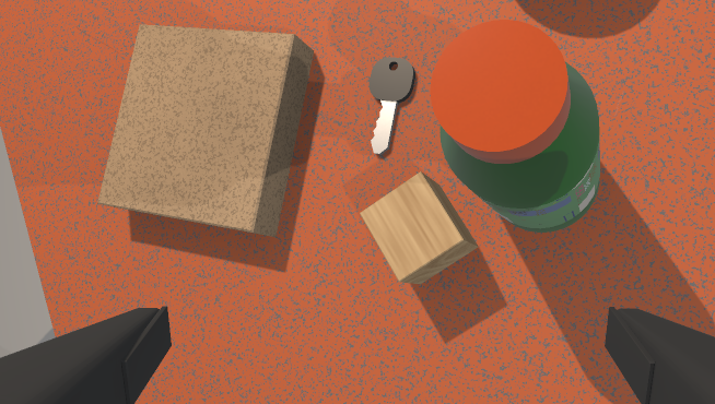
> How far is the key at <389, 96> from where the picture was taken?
26.2 cm.
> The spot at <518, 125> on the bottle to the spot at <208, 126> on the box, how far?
16.9 cm.
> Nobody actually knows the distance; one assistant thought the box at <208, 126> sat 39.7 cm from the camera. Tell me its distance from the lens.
27.2 cm.
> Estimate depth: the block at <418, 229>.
22.3 cm.
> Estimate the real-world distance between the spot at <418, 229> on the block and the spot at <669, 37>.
11.8 cm.
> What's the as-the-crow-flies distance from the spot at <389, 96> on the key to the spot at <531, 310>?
10.3 cm.
